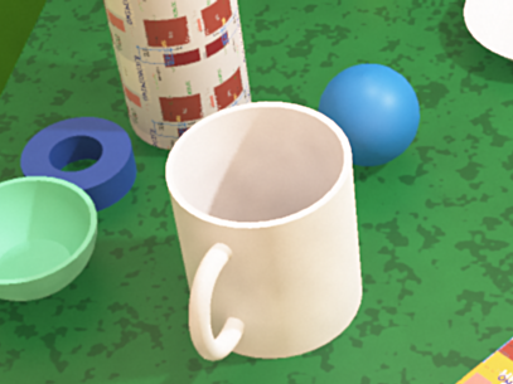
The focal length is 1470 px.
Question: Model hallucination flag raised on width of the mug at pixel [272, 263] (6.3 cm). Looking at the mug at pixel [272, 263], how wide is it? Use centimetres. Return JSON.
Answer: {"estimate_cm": 8.8}

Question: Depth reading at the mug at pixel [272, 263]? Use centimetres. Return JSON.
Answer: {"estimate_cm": 70.7}

